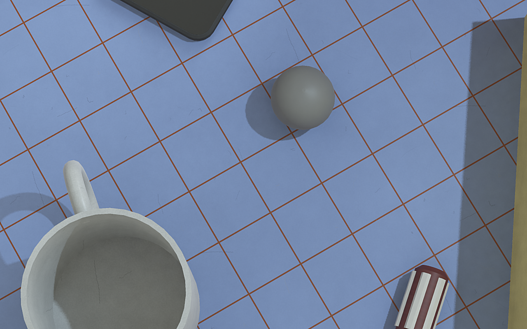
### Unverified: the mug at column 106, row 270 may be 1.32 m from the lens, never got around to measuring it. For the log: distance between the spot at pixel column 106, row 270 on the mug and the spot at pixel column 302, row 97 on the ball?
approximately 0.15 m

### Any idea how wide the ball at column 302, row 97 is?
approximately 0.04 m

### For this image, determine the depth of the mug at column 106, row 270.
approximately 0.79 m

